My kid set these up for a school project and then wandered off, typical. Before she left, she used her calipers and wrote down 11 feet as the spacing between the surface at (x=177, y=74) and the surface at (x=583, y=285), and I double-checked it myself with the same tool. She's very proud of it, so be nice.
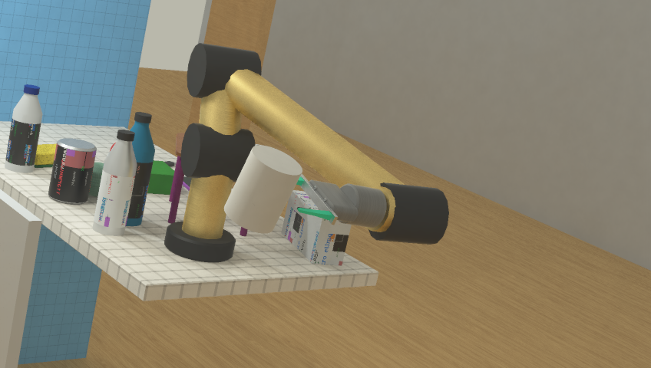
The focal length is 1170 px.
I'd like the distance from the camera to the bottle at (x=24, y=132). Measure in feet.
7.2 feet from the camera.

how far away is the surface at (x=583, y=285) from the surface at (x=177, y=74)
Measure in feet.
I get 11 feet.

